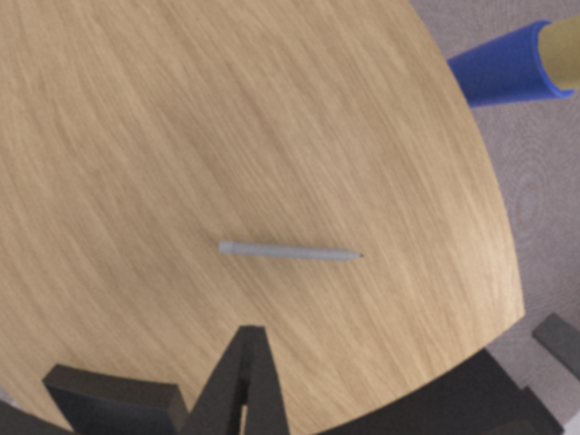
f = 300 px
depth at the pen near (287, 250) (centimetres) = 24.3
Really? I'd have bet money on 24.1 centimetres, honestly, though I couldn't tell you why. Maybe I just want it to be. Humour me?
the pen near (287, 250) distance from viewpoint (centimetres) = 24.3
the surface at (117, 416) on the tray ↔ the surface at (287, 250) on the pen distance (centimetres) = 36.5
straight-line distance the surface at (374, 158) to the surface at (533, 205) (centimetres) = 157
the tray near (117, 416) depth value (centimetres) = 30.8
